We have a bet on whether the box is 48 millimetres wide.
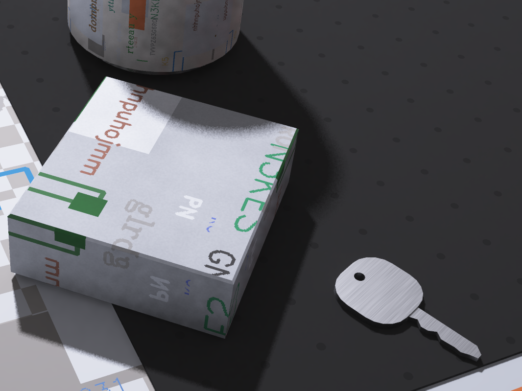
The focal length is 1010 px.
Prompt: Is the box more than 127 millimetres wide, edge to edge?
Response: no

